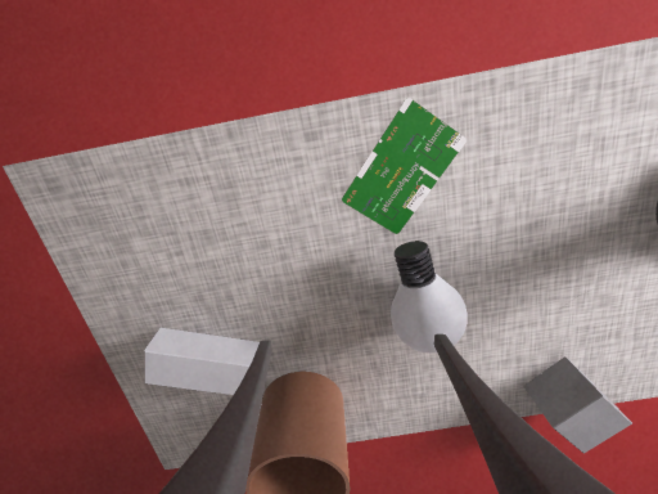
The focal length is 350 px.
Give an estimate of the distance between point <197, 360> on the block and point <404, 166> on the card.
About 22.2 centimeters.
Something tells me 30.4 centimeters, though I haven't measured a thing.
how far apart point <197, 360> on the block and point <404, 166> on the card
About 22.2 centimeters.
